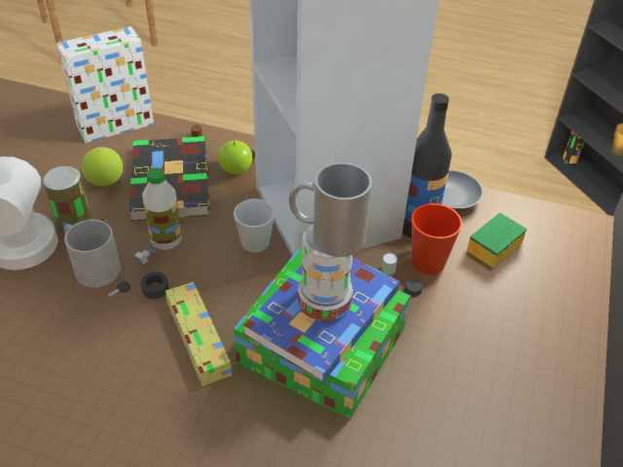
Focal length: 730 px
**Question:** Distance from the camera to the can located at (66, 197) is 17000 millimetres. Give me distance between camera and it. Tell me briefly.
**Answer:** That 17000 millimetres doesn't fit this picture. I'd estimate 1331 millimetres.

